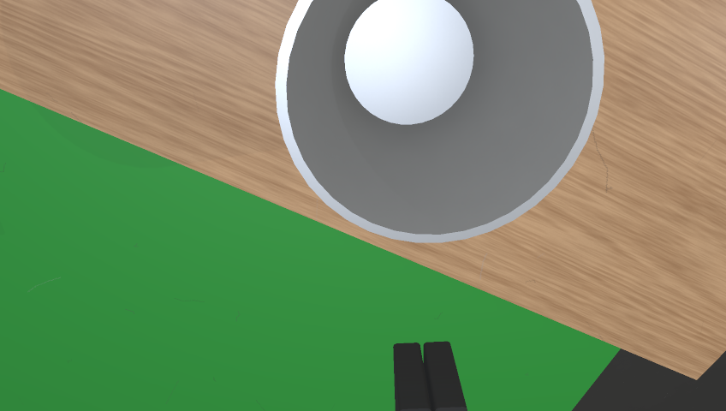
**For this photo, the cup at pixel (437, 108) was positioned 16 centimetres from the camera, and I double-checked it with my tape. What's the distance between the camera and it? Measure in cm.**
16

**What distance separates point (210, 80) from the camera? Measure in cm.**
15.9

